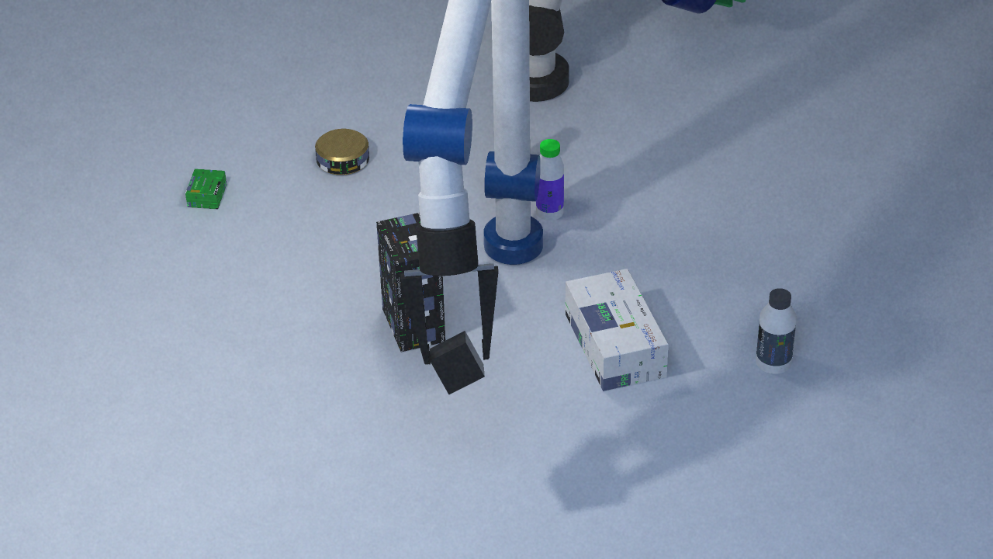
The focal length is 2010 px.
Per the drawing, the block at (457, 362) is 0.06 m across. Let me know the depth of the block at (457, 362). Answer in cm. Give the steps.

Physical span = 6.0 cm (as stated)
Edges: (437, 373), (476, 352)
Span in pixels = sqrt((476 - 437)**2 + (373 - 352)**2) = 44 px
Depth = focal length * physical span / span in pixels = 2010 * 6.0 / 44 = 274.1 cm
